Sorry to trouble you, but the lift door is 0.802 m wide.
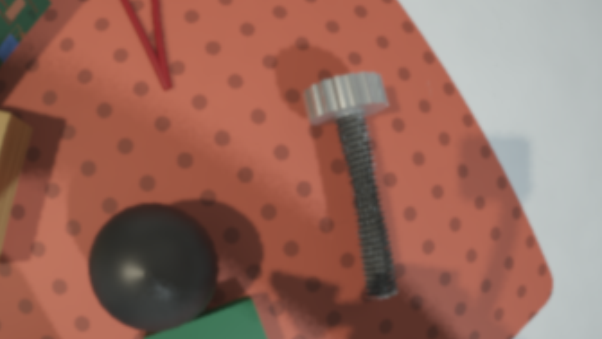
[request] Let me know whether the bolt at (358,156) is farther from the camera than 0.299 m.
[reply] Nope.
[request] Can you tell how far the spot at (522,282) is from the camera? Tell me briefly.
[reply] Approximately 0.309 m.
